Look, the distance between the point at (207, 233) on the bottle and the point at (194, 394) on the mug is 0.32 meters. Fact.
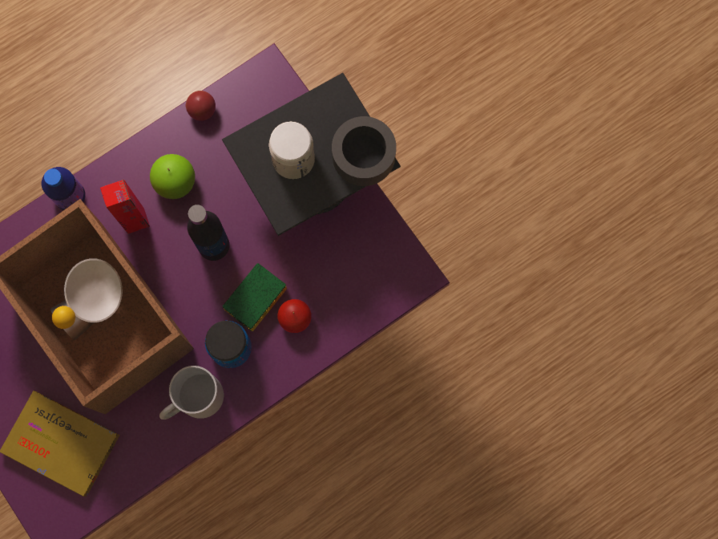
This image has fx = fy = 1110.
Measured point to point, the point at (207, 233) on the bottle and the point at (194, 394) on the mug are 0.32 meters apart.
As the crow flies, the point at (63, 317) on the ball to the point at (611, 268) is 1.52 meters.
